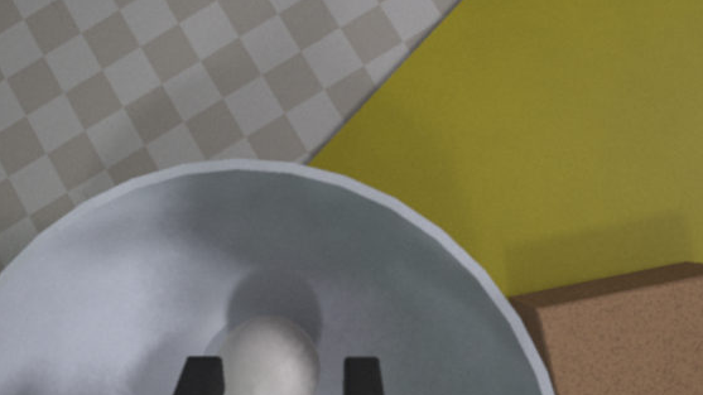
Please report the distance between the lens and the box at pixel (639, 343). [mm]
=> approx. 163 millimeters
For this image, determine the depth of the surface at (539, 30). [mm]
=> approx. 200 millimeters
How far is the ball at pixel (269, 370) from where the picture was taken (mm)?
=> approx. 150 millimeters
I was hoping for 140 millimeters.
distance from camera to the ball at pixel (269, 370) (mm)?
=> approx. 150 millimeters
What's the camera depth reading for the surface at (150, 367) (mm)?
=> approx. 181 millimeters
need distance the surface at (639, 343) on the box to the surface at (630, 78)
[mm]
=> approx. 110 millimeters
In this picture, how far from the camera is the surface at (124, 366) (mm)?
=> approx. 175 millimeters
